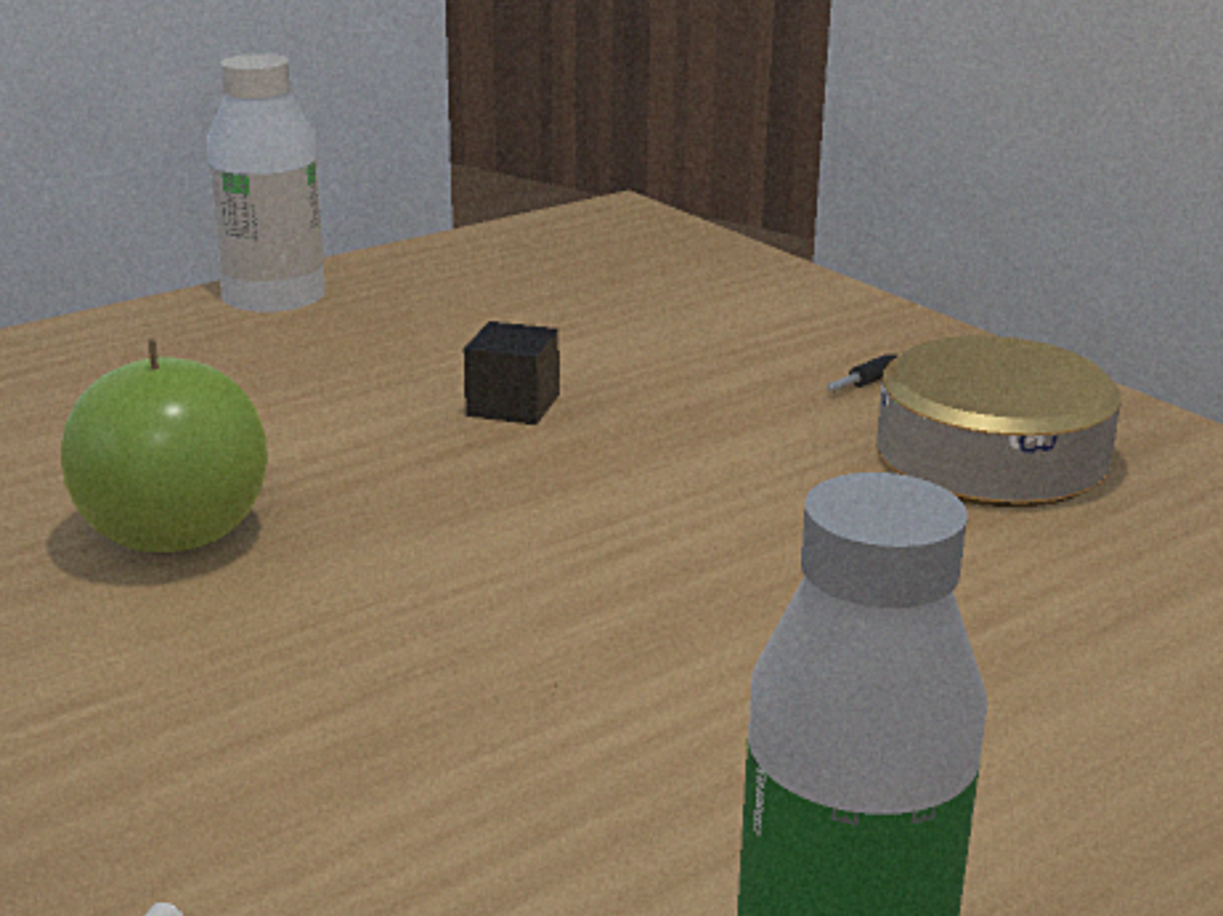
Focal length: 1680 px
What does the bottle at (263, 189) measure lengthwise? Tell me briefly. About 114 mm, I think.
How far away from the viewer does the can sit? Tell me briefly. Estimated at 586 mm.
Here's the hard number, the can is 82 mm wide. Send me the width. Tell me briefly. 82 mm
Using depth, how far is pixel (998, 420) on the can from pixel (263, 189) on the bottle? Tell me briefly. It comes to 348 mm.
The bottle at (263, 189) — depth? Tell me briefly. It's 758 mm away.
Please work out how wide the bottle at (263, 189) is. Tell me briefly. 47 mm wide.
